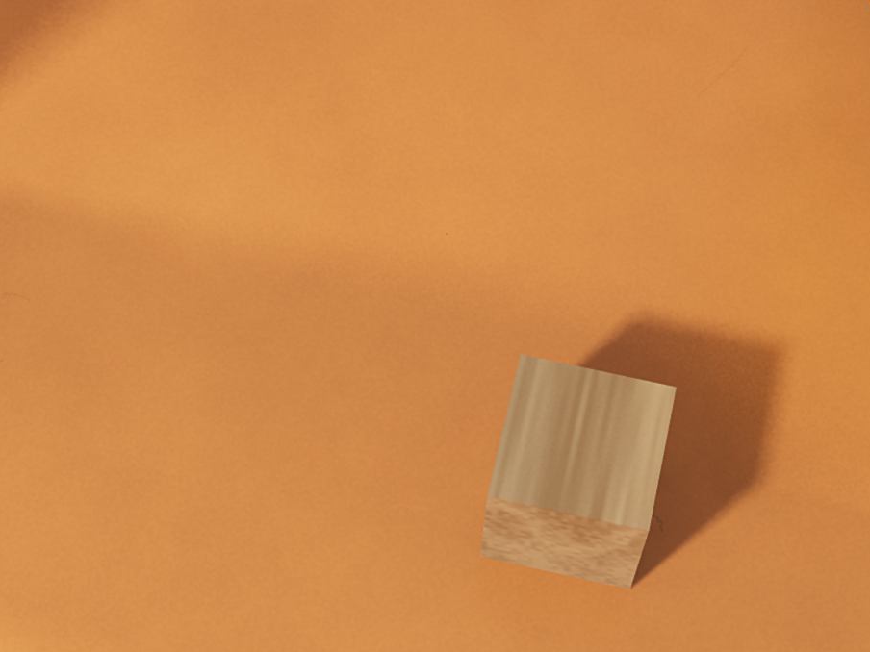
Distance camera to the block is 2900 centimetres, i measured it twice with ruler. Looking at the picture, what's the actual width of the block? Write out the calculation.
2900 centimetres can't be right, so I'll go by the picture.
Depth ~ 30.1 cm
Endpoints: (497, 454), (657, 489)
Size in the image = sqrt((657 - 497)**2 + (489 - 454)**2) = 164 px
Focal length ~ 1900 px
Actual size = depth * size in the image / focal length = 30.1 * 164 / 1900 = 2.6 cm
